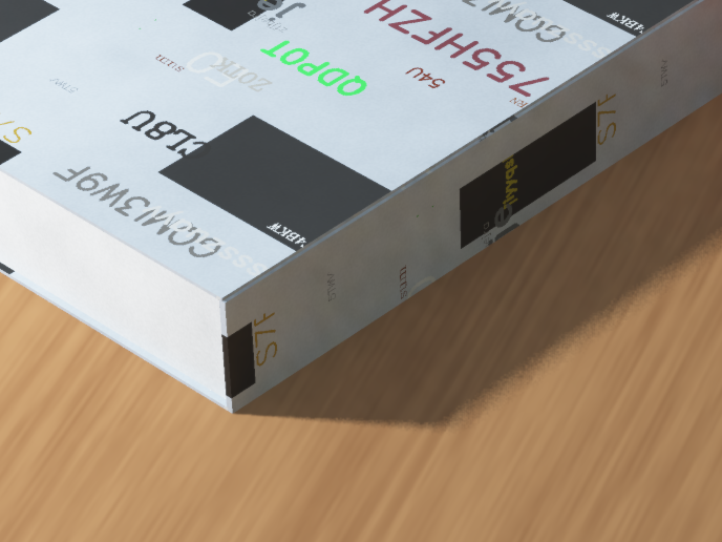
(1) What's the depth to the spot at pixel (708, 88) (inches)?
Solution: ~42.5 inches
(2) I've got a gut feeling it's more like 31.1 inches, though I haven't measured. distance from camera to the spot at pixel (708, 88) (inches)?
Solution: ~42.5 inches
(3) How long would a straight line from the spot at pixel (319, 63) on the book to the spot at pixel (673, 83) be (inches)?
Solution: ~3.8 inches
